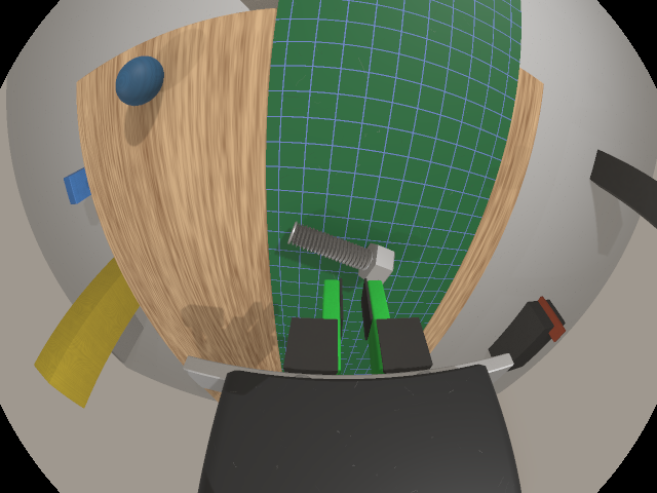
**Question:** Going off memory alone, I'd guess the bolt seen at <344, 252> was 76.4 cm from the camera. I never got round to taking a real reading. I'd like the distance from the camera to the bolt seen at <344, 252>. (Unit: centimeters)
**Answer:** Estimated at 18.1 cm.

